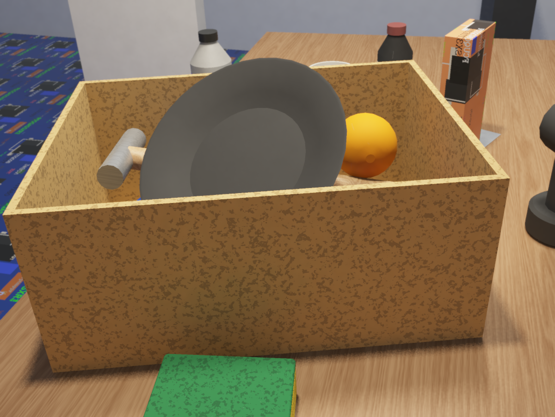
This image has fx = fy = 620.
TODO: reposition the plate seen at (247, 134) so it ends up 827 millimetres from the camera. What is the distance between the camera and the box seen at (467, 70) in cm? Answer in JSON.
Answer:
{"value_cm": 79.8}
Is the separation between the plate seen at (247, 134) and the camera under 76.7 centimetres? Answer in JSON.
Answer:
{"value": true}
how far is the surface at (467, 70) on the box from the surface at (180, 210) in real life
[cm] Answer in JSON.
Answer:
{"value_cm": 47.7}
